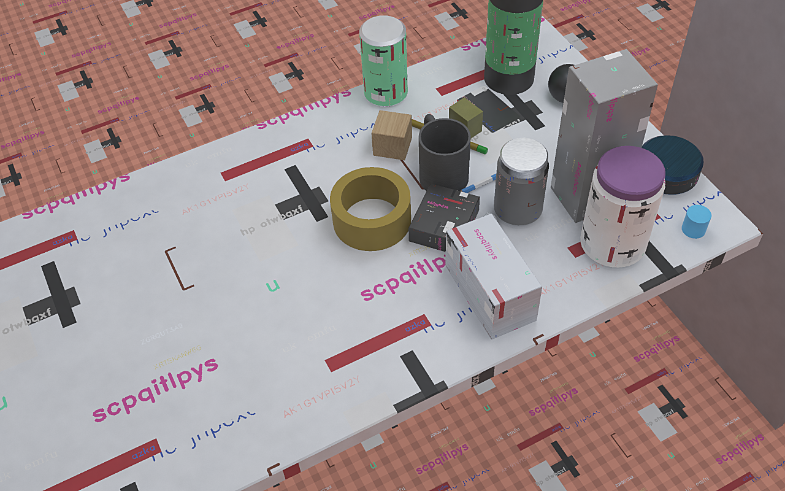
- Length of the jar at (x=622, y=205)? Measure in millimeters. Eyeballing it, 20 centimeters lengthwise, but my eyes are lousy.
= 157
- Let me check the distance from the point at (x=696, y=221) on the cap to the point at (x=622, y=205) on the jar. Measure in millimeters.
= 156
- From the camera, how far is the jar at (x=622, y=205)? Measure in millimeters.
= 1058
